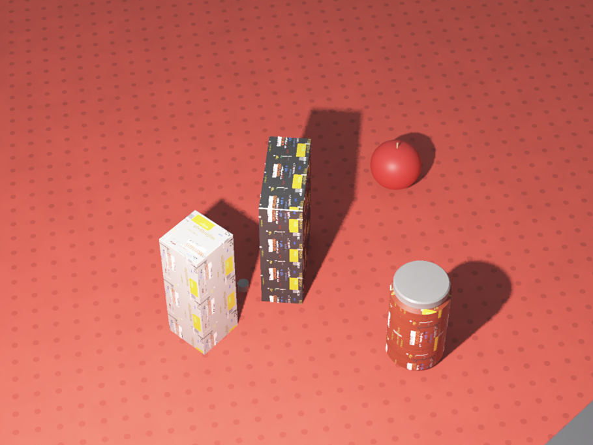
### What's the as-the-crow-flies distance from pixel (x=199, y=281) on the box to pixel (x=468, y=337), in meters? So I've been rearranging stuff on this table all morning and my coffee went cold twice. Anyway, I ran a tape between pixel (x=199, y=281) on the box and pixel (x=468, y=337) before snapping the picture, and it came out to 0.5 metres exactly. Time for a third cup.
0.5 metres

